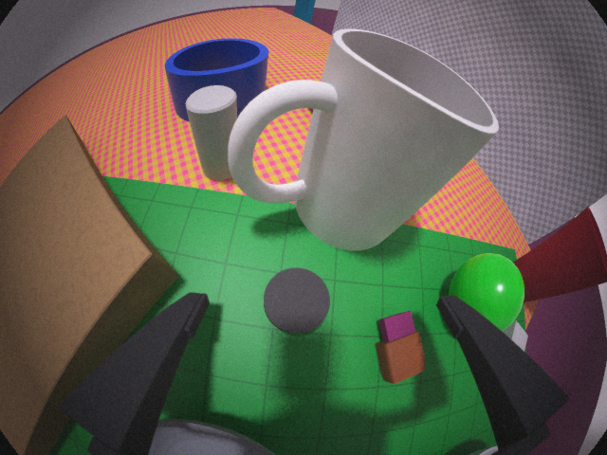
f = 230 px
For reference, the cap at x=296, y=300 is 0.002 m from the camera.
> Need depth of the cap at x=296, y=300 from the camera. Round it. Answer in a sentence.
Roughly 0.1 m. The 0.002 m figure must have the wrong number or unit.
